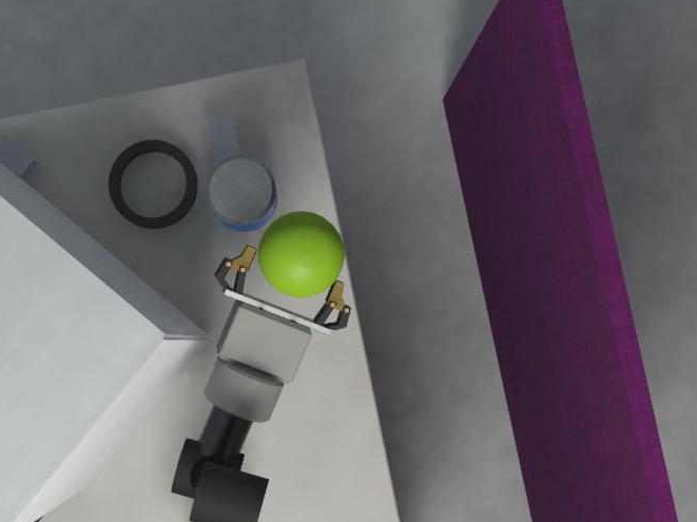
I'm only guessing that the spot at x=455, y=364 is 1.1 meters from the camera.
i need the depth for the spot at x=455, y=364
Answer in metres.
2.4

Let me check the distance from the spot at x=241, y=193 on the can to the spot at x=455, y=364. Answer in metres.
0.8

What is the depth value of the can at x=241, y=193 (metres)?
1.7

